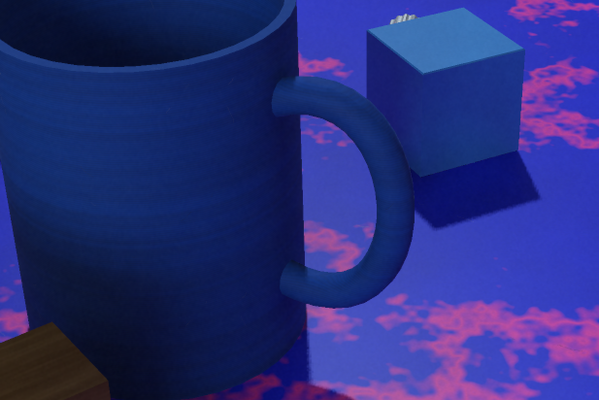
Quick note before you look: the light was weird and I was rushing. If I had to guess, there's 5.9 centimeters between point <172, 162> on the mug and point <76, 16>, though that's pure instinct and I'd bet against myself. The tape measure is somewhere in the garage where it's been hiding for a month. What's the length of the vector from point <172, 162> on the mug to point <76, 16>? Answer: 7.8 centimeters
